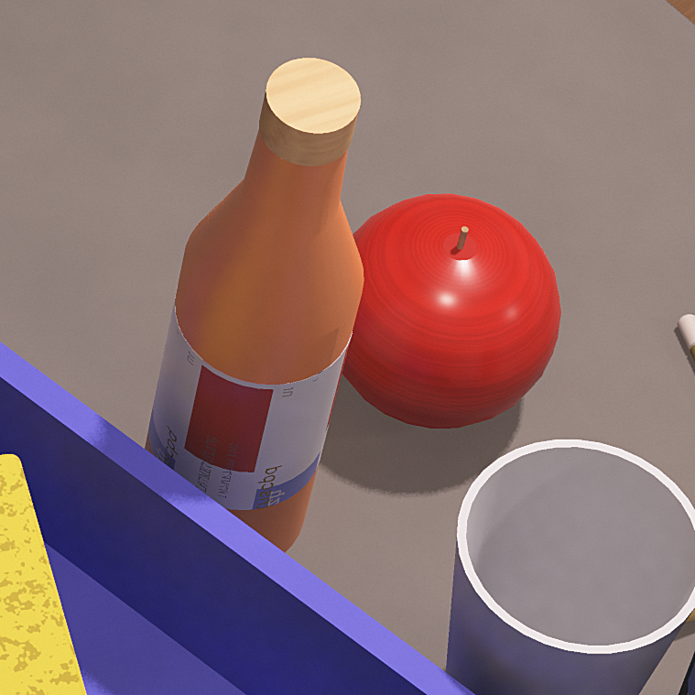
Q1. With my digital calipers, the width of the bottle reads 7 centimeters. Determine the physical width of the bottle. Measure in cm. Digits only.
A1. 7

